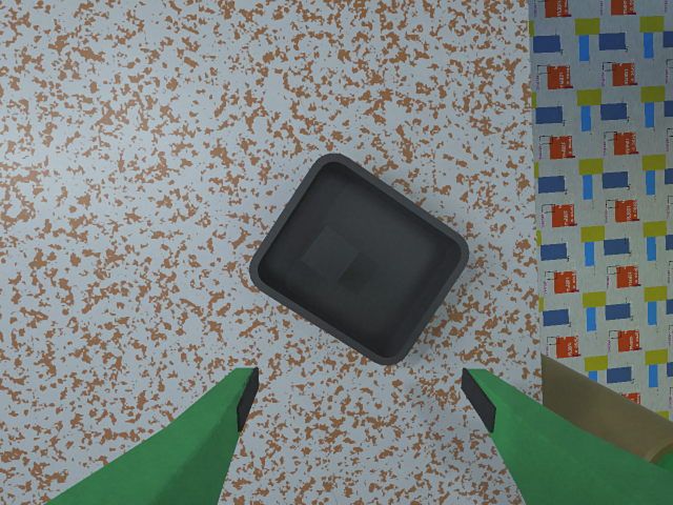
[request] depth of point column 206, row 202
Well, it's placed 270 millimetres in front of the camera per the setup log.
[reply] 270 millimetres
